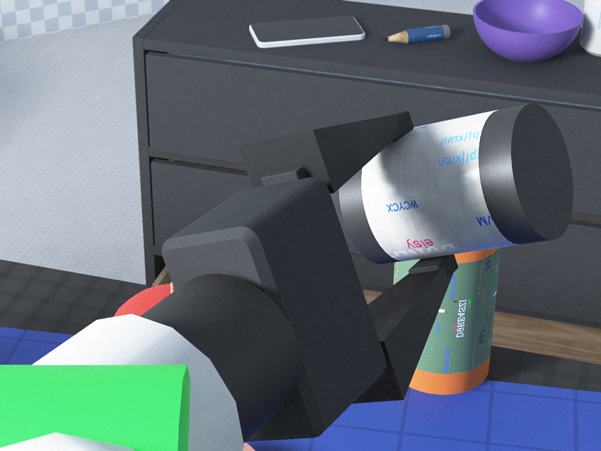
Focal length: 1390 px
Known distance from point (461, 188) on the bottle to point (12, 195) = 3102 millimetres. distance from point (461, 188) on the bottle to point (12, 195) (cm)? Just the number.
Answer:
310.2
